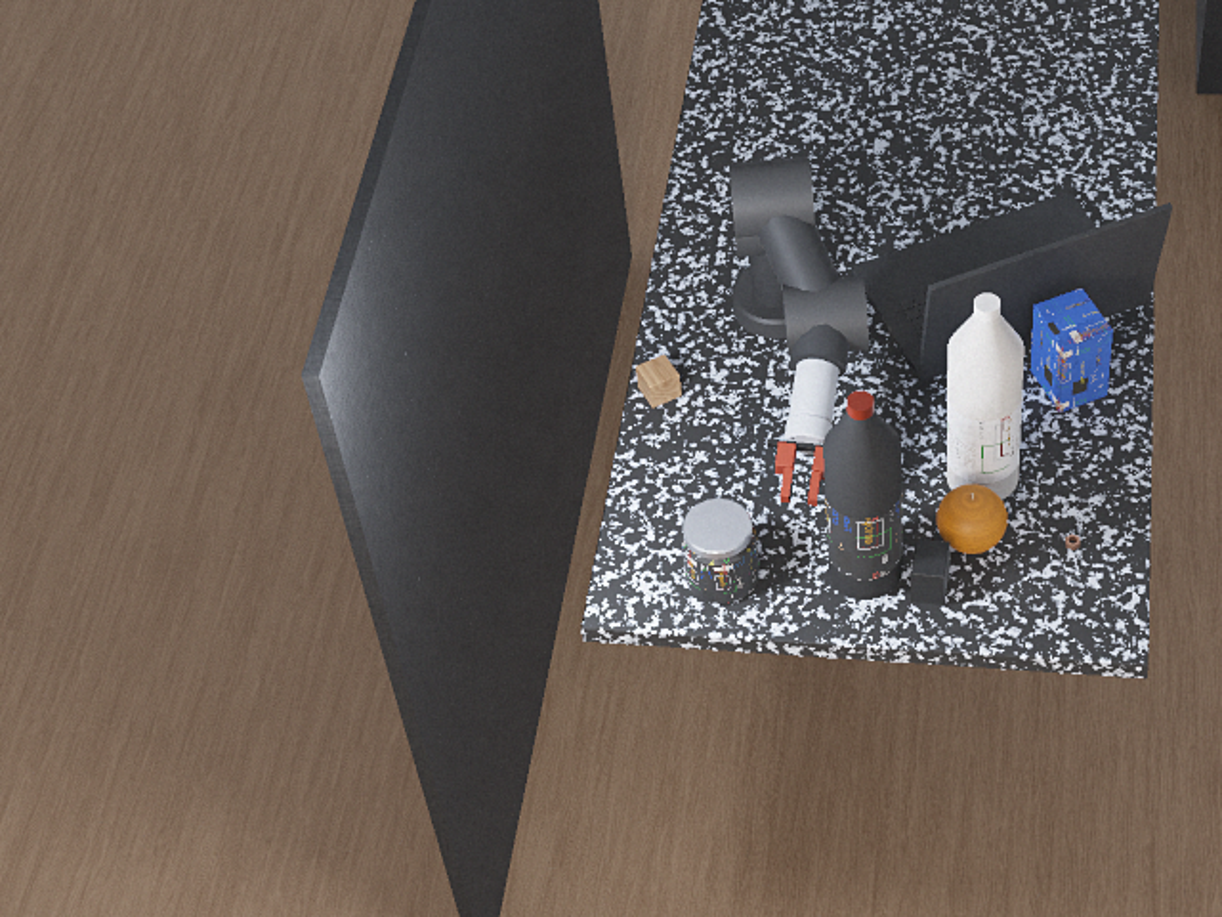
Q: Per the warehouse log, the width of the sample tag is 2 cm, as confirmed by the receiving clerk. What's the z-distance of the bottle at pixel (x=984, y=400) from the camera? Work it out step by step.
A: Actual size ~ 8.4 cm
Endpoints: (948, 396), (1020, 396)
Size in pixels = 1020 - 948 = 72 px
Focal length ~ 2460 px
Depth = focal length * actual size / size in pixels = 2460 * 8.4 / 72 = 287.0 cm
